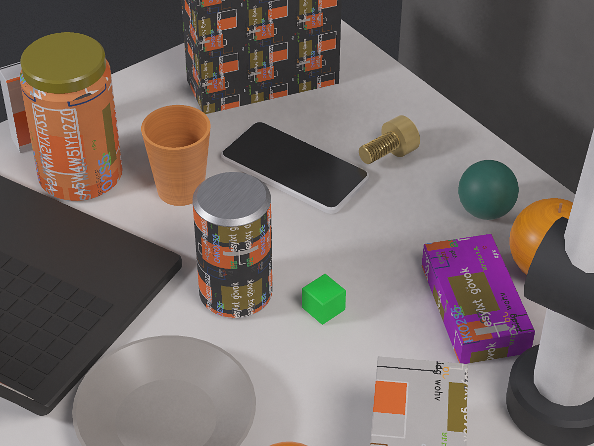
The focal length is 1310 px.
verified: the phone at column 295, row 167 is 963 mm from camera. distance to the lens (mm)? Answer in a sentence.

The stated value is 963 mm.

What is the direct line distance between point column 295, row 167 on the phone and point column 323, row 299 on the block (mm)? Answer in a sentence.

It comes to 145 mm.

